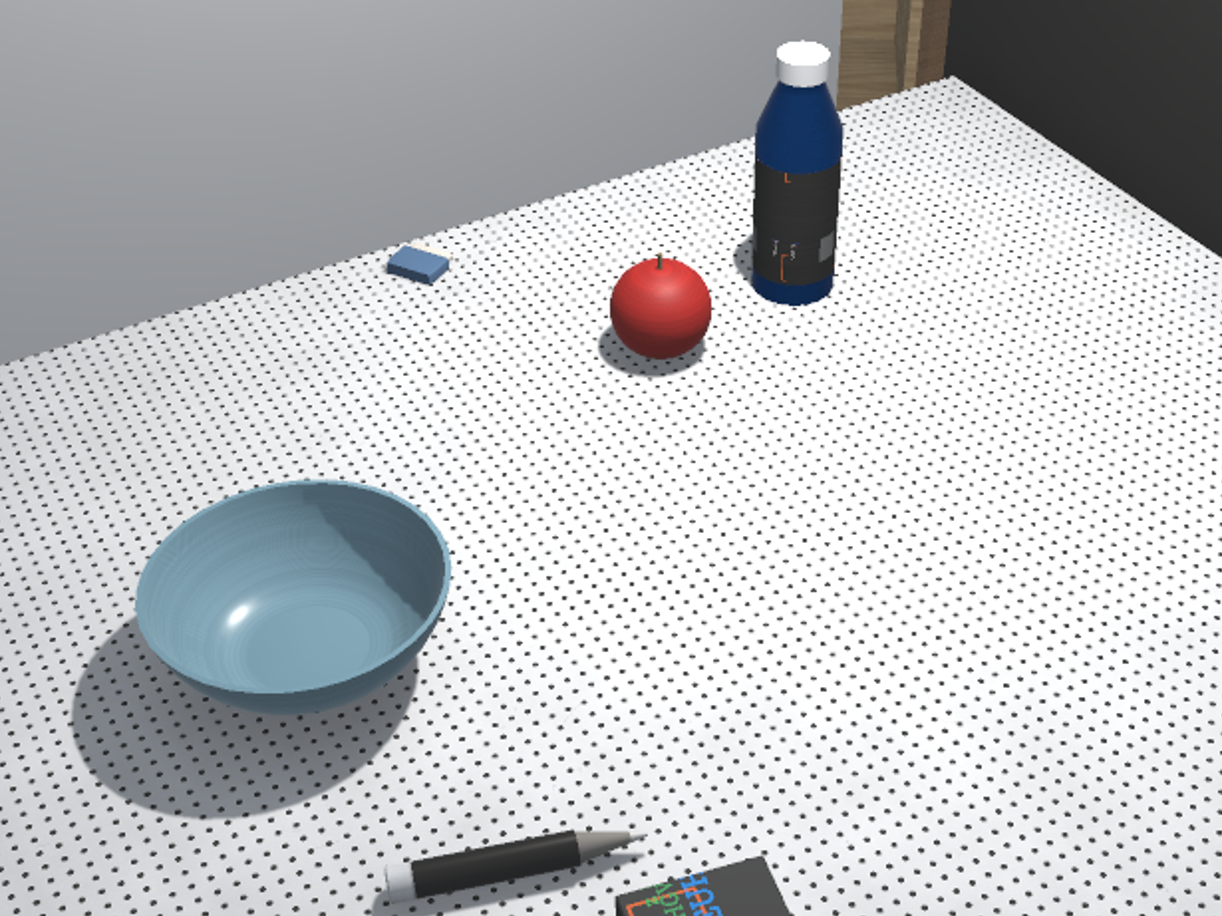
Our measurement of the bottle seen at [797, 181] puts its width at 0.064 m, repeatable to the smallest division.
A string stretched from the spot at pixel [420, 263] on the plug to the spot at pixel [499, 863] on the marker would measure 0.631 m.
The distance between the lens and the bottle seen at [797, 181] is 1.363 m.
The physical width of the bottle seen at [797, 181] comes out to 0.064 m.
